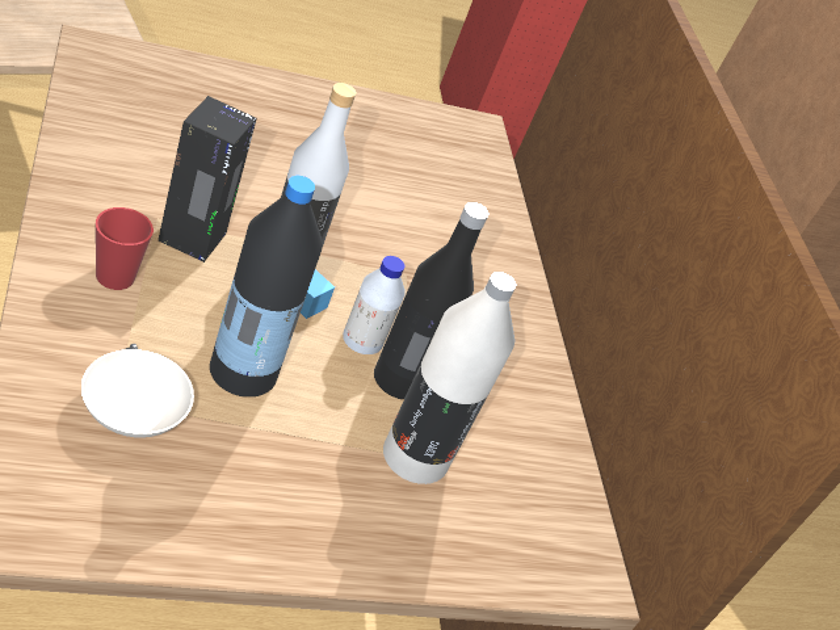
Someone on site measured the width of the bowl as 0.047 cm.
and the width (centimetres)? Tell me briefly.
About 13 cm, going by the photo. Is 0.047 cm a typo?

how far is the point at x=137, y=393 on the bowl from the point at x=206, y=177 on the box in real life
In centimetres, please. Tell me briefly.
roughly 30 cm

